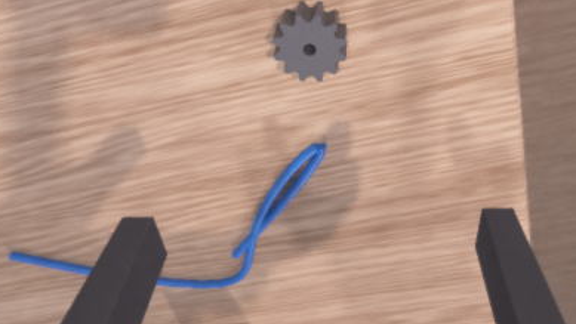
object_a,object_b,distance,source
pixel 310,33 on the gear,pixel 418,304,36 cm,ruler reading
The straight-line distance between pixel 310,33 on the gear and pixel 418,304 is 36 cm.
